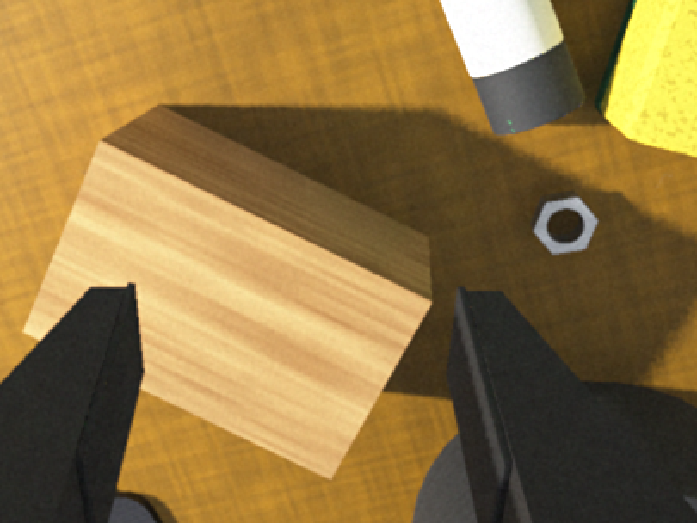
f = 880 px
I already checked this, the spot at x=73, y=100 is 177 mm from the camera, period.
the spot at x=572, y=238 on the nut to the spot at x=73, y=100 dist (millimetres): 105
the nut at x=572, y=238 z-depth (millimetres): 176
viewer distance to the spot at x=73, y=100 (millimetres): 177
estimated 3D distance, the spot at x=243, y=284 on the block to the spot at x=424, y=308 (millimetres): 31
